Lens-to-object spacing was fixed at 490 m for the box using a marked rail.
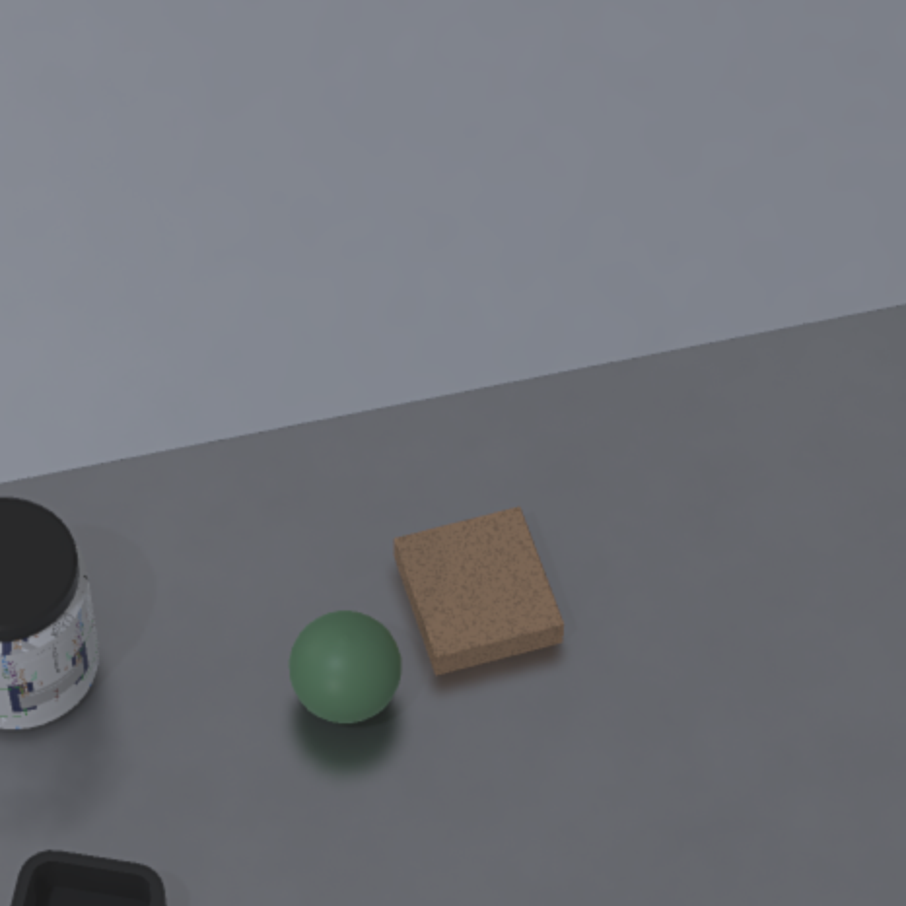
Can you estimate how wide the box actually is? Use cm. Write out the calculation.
490 m can't be right, so I'll go by the picture.
Distance from the camera ≈ 172.9 cm
Edges: (413, 607), (543, 573)
Apparent size = √((543 − 413)² + (607 − 573)²) = 134 px
Focal length ≈ 3380 px
Actual size = distance from the camera × apparent size ÷ focal length = 172.9 × 134 ÷ 3380 = 6.9 cm
